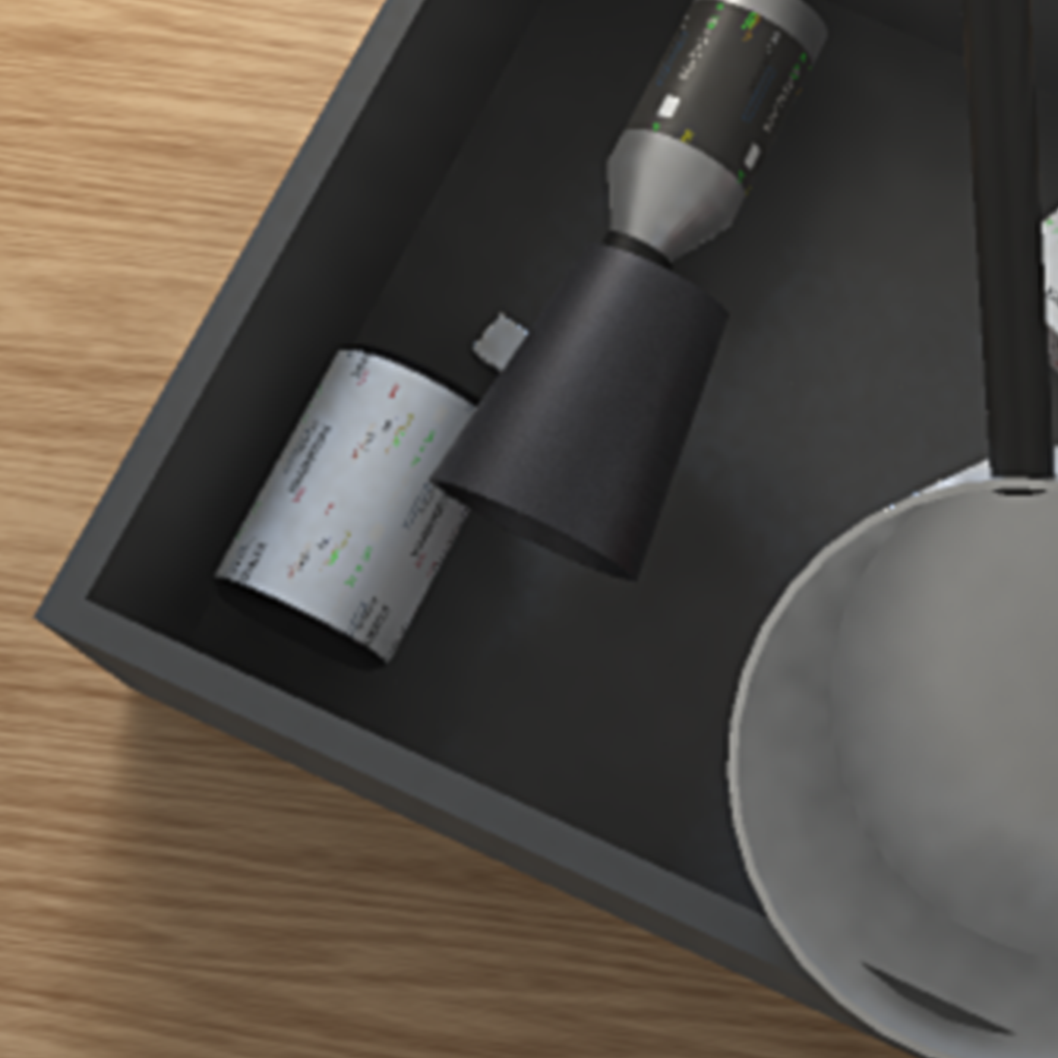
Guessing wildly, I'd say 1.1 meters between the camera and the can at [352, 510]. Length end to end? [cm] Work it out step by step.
Depth ≈ 108.3 cm
Opposite edges: (290, 639), (434, 369)
Apparent size = √((434 − 290)² + (639 − 369)²) = 306 px
Focal length ≈ 2840 px
Actual size = depth × apparent size / focal length = 108.3 × 306 / 2840 = 11.7 cm
